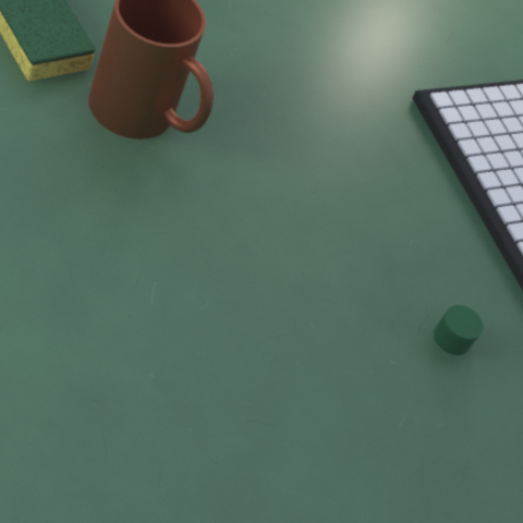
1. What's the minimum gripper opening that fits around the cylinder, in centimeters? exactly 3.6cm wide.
3.6cm
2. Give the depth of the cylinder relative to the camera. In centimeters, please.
The depth is 123.8cm.
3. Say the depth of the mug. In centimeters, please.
It's 123.8cm away.
